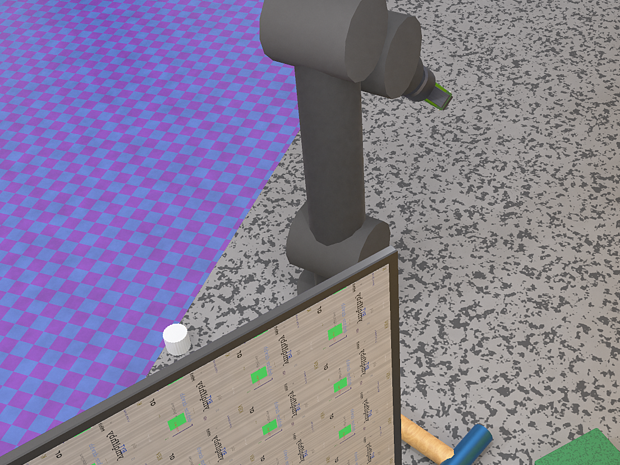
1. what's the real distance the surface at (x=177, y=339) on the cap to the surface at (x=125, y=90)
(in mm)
1865 mm.
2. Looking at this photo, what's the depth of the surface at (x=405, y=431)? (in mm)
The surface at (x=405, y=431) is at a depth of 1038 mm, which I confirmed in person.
1038 mm.
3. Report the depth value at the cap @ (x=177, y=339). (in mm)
1165 mm.
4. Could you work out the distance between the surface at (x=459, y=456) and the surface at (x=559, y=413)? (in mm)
151 mm.
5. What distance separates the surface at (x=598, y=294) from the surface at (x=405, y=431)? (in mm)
358 mm.
